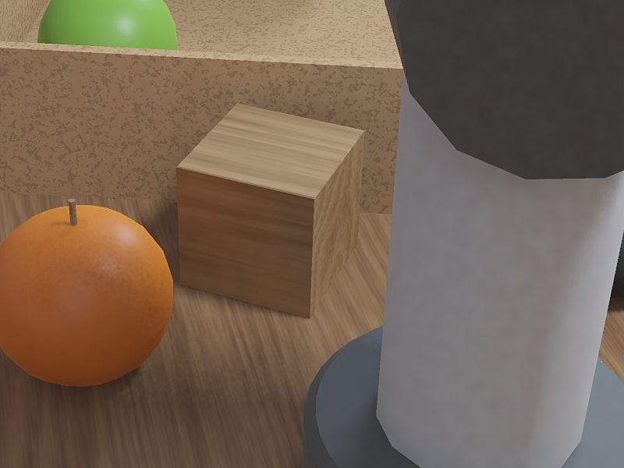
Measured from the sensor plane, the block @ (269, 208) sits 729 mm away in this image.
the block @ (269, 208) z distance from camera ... 729 mm
